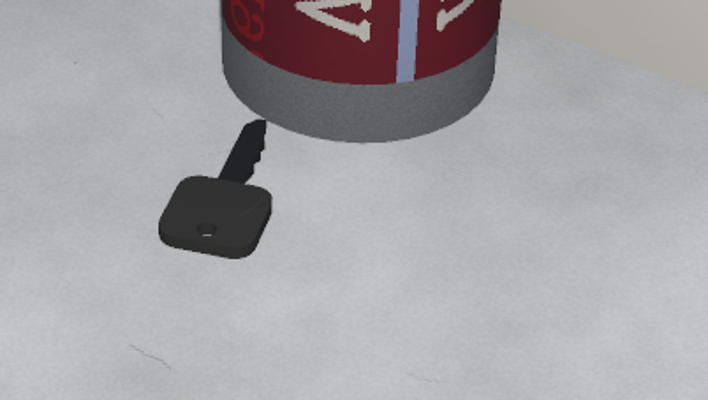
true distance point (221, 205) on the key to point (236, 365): 43 millimetres
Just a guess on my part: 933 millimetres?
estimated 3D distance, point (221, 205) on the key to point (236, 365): 43 millimetres
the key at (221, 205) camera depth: 400 millimetres
